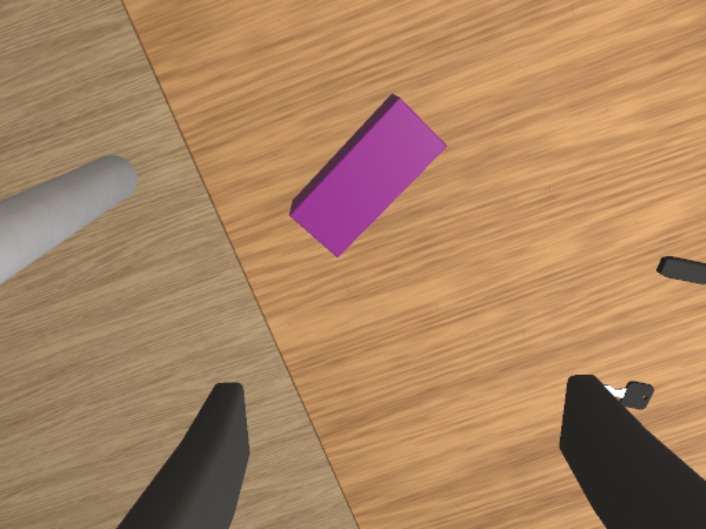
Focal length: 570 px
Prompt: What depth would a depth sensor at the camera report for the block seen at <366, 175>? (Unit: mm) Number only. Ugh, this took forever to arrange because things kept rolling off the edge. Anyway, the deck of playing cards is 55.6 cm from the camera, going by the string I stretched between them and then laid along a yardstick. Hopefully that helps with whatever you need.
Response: 356

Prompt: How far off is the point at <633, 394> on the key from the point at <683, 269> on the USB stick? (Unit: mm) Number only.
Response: 113

